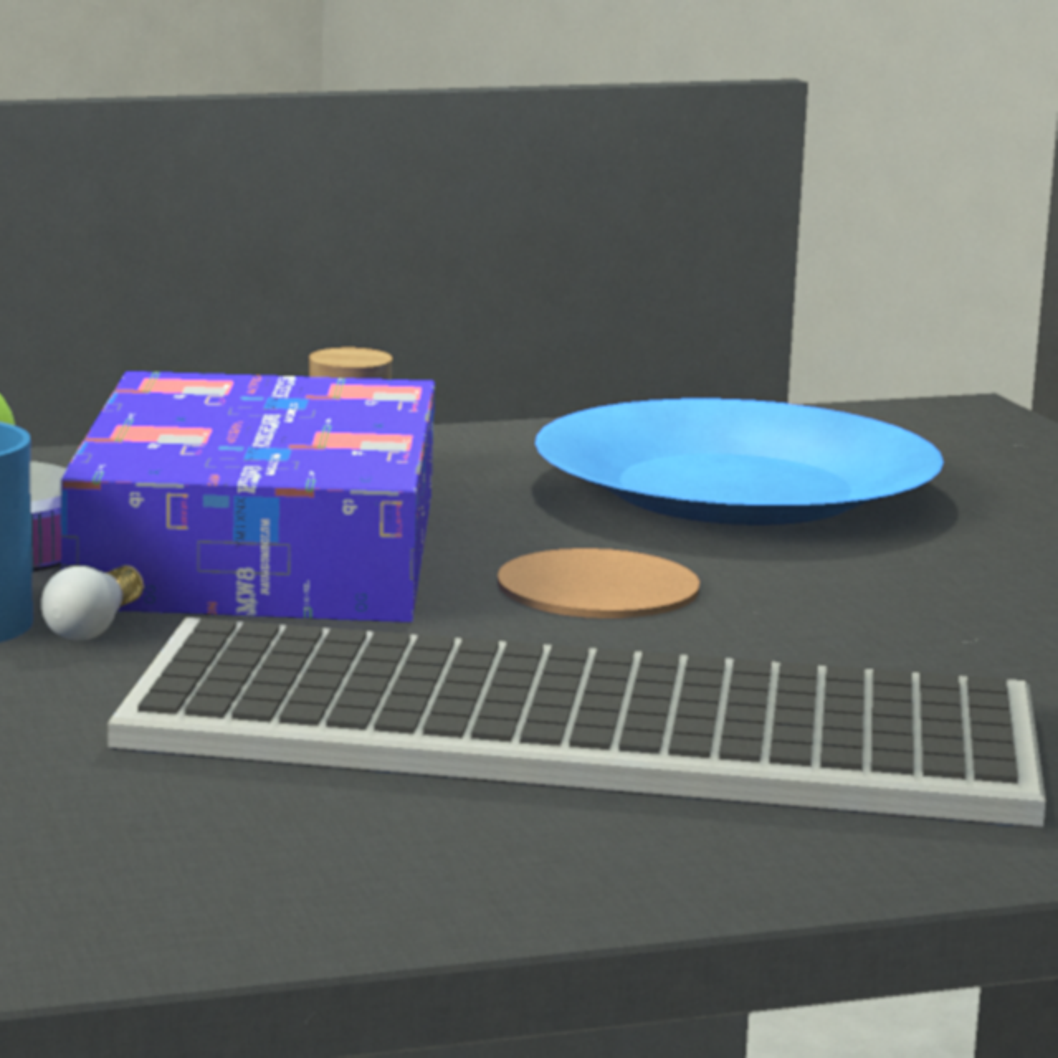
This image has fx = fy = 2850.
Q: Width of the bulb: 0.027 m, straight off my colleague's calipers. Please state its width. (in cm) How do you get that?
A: Physical size = 2.7 cm (given)
No estimate is needed, so the answer is 2.7 cm.
